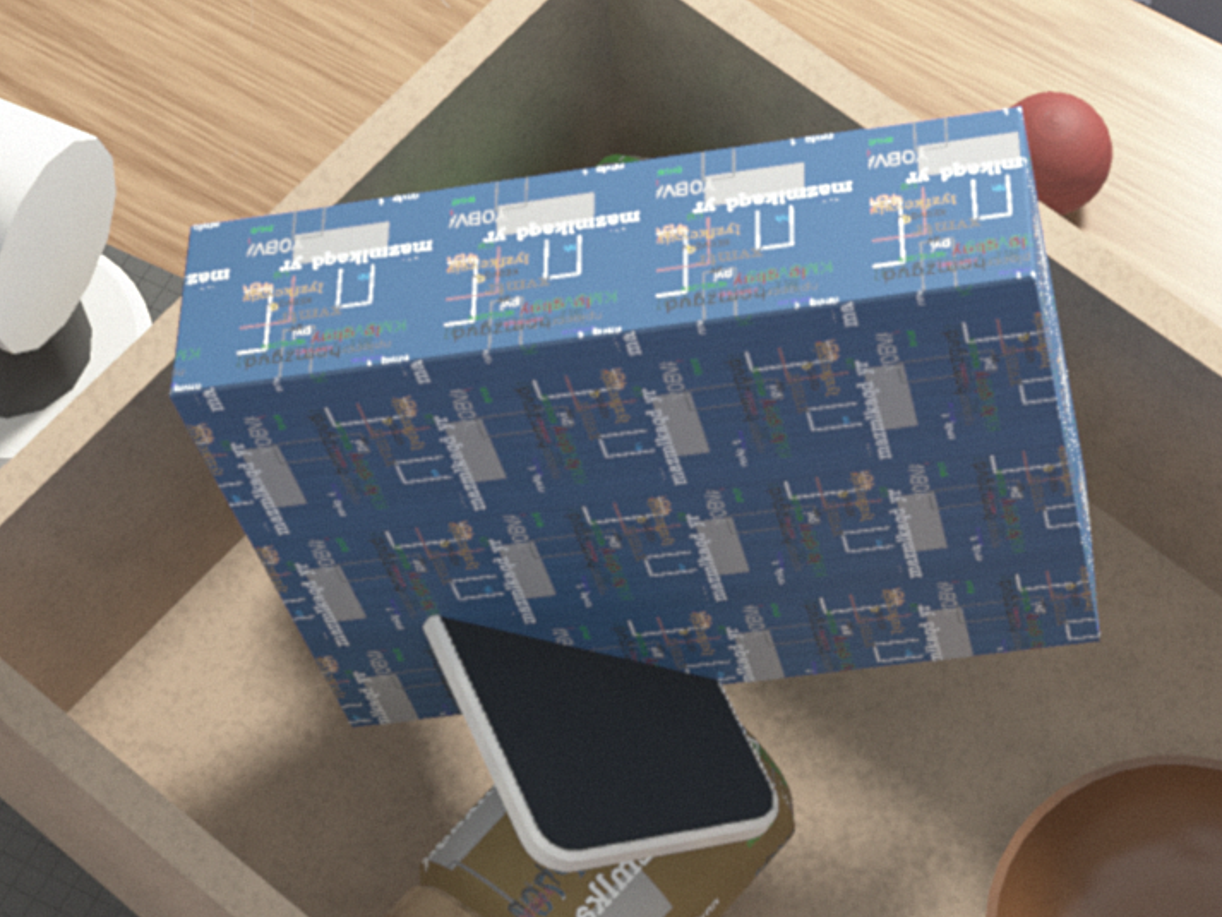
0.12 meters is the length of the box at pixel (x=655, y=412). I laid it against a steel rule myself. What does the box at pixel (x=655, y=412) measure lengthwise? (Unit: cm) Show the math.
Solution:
Real size ≈ 12.0 cm, as given
There's nothing to calculate: the length is 12.0 cm.
